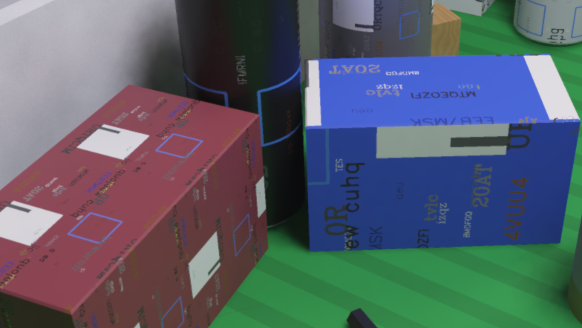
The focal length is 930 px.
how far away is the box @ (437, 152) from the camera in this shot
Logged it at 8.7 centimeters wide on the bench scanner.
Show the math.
Physical size = 8.7 cm (as stated)
Opposite edges: (307, 155), (575, 148)
Size in the image = √((575 - 307)² + (155 - 148)²) = 268 px
Depth = focal length × physical size / size in the image = 930 × 8.7 / 268 = 30.2 cm
